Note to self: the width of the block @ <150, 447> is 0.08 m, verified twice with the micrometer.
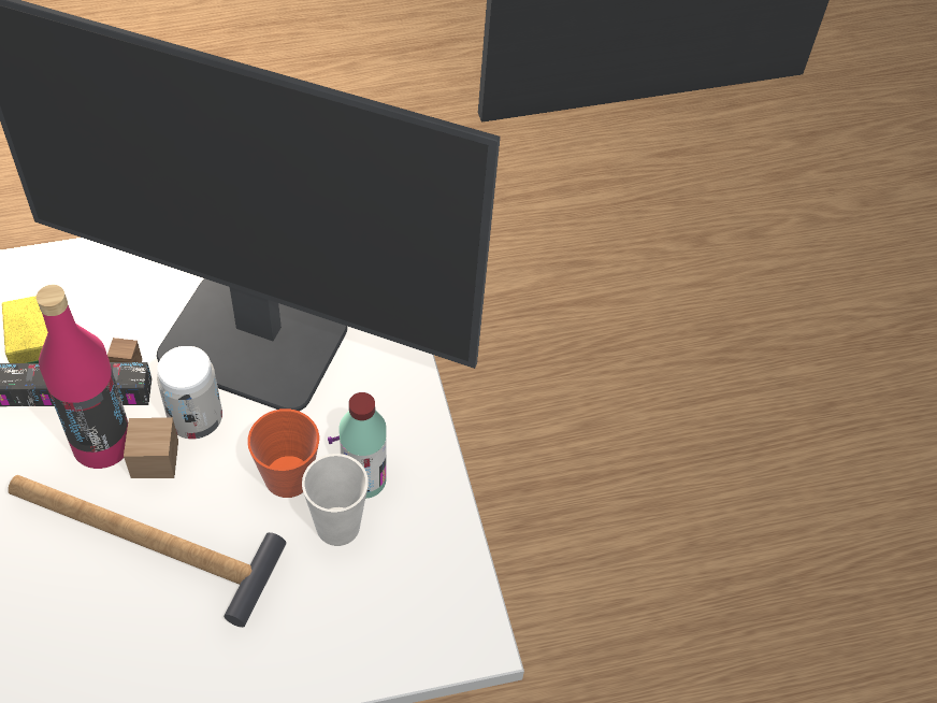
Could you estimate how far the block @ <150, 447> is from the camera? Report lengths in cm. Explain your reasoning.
Actual size = 8.0 cm, as given
Edges: (125, 448), (177, 448)
Size in pixels = 177 - 125 = 52 px
Focal length: about 1210 px
Depth = focal length * actual size / size in pixels = 1210 * 8.0 / 52 = 186.2 cm
